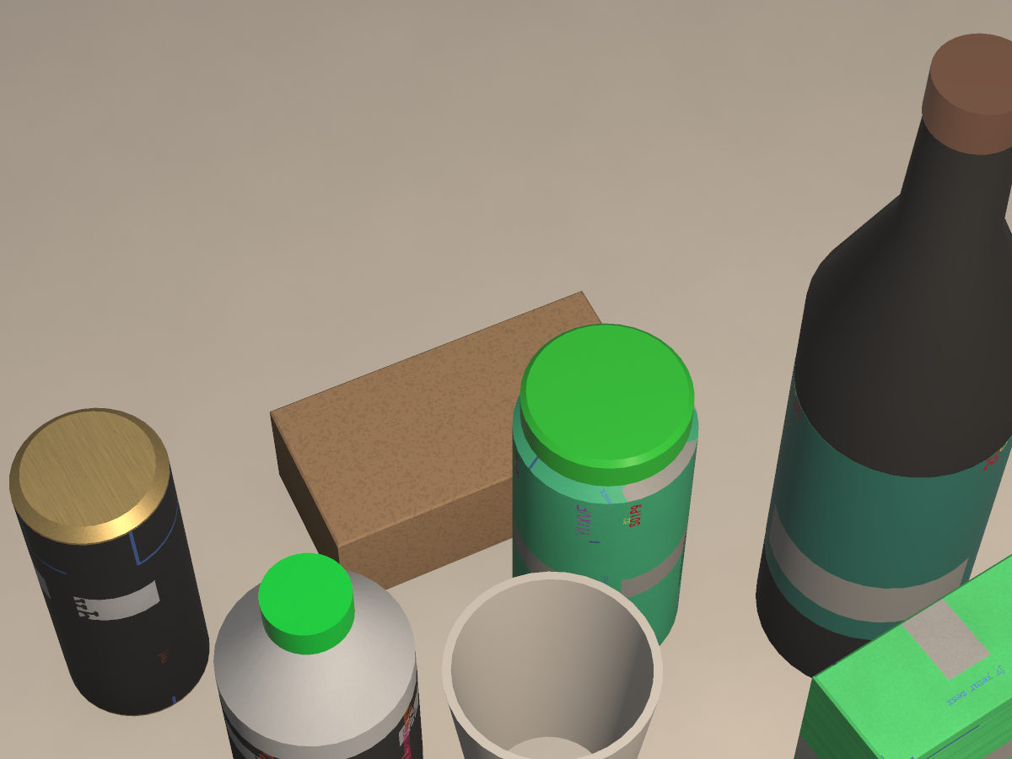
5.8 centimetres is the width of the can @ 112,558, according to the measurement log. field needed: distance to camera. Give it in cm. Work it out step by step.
Actual size ≈ 5.8 cm (from the question)
Edge pixels: (38, 580), (187, 543)
Apparent size = √((187 - 38)² + (580 - 543)²) = 154 px
Focal length ≈ 2370 px
Distance from the camera = focal length × actual size / apparent size = 2370 × 5.8 / 154 = 89.3 cm
